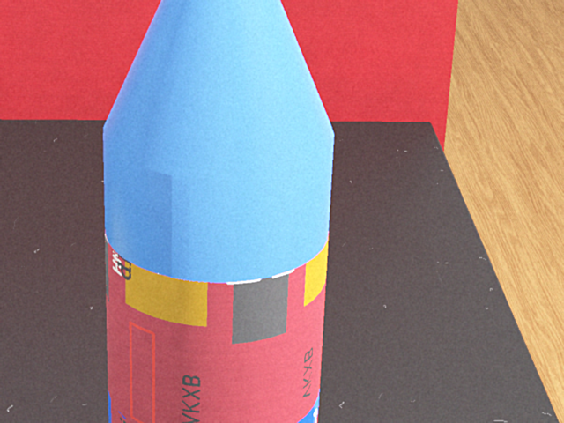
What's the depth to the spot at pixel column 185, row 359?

Roughly 466 mm.

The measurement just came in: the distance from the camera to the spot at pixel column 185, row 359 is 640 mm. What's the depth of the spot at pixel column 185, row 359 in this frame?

640 mm.

